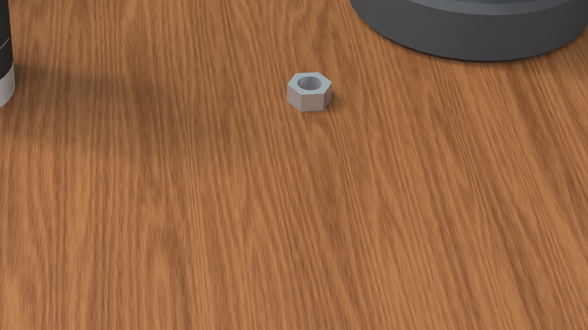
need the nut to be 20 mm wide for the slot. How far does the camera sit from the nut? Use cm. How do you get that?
Physical size ≈ 2.1 cm
Edge pixels: (287, 91), (331, 91)
Size in pixels = 331 − 287 = 44 px
Focal length ≈ 1540 px
Distance from the camera = focal length × physical size / size in pixels = 1540 × 2.1 / 44 = 73.5 cm
